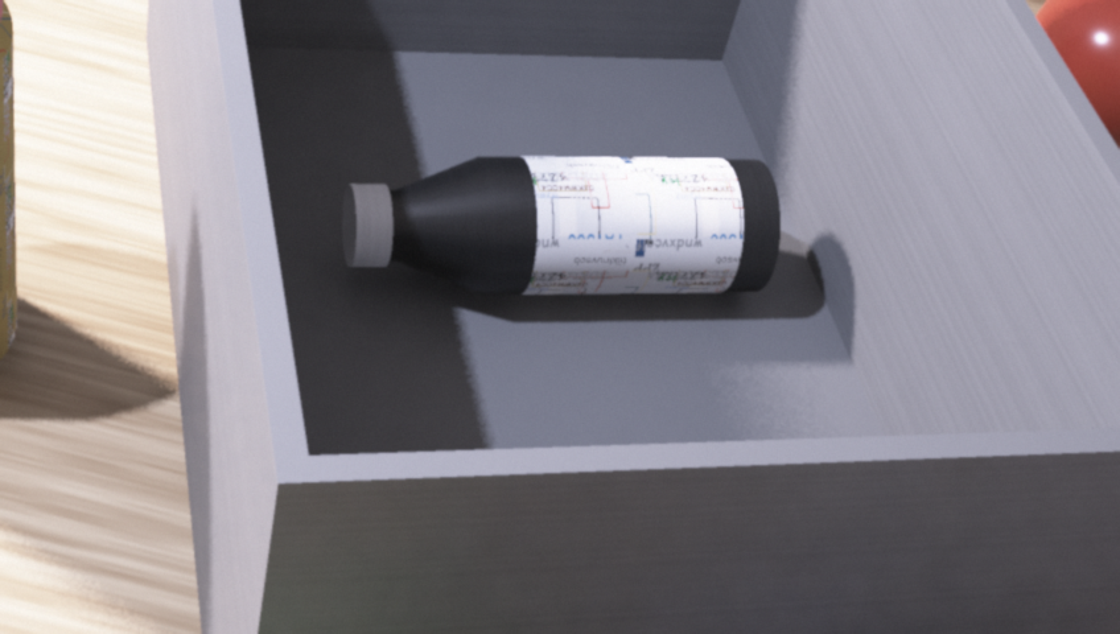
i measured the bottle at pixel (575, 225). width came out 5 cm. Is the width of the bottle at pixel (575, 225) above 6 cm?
no
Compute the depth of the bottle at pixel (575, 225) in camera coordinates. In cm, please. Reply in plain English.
Seen from the camera, the bottle at pixel (575, 225) lies at a depth of 66.9 cm.
